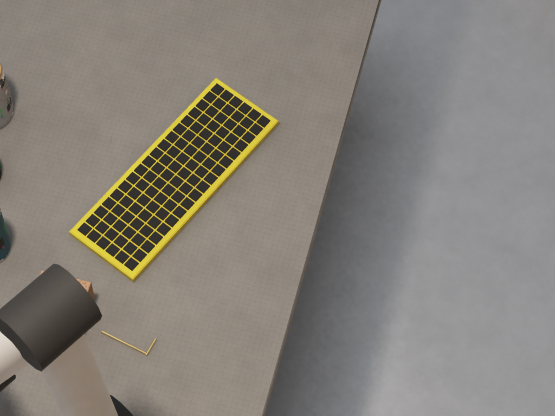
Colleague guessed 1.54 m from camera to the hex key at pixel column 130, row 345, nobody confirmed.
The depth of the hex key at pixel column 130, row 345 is 2.32 m.
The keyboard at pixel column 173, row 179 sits 2.44 m from the camera.
